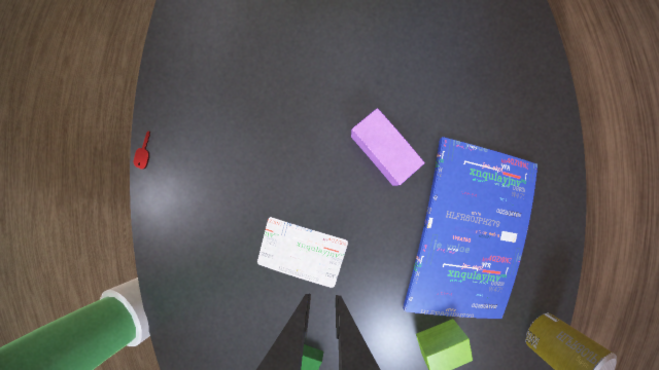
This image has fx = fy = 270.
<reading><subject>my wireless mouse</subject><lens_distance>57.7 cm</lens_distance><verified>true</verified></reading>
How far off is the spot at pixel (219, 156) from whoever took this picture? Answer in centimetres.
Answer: The distance from the camera to the spot at pixel (219, 156) is 28.5 cm.
